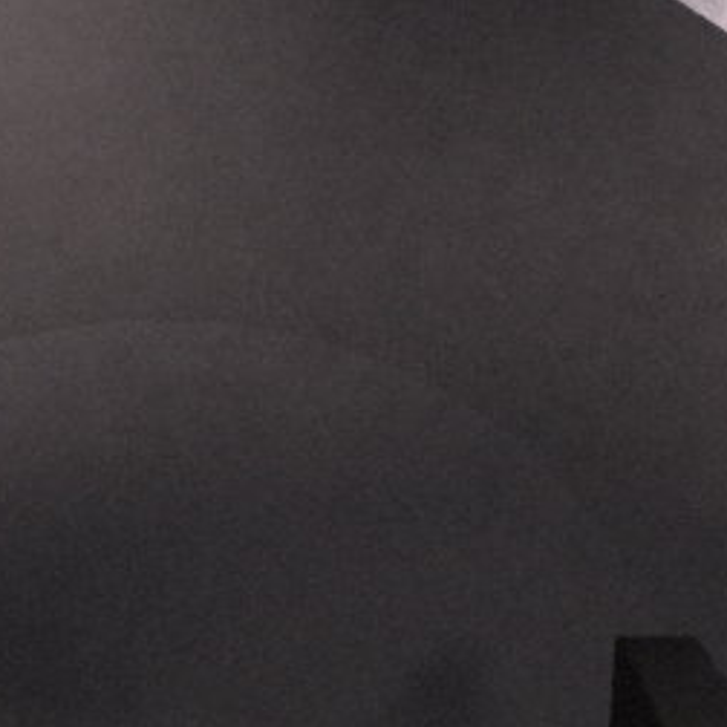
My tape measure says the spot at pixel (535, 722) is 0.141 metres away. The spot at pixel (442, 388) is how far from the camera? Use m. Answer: The camera is 0.129 metres from the spot at pixel (442, 388).
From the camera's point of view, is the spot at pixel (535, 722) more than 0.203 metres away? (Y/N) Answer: N
